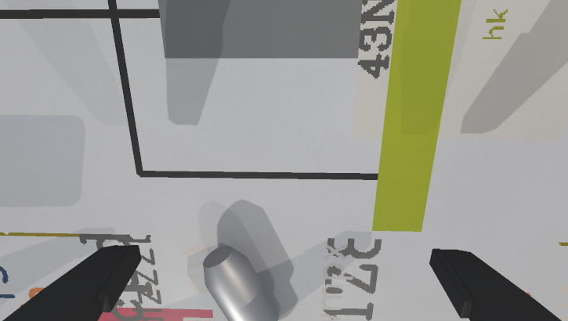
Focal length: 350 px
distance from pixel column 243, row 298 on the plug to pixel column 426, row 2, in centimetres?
10.6 cm
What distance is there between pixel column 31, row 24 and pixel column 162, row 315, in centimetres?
11.3 cm
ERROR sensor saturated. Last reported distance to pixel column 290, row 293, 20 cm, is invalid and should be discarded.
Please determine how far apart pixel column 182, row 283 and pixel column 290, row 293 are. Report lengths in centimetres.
4.2 cm
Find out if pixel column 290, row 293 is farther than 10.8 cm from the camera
yes
